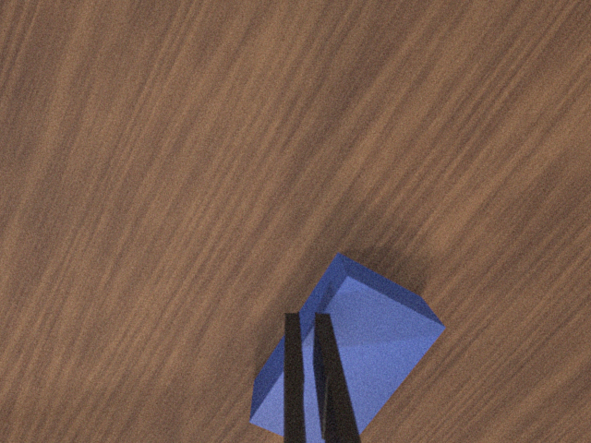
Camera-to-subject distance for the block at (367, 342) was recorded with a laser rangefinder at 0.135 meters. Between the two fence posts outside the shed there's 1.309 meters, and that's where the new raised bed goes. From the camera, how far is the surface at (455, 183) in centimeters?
14.2 cm
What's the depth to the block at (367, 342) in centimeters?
13.5 cm
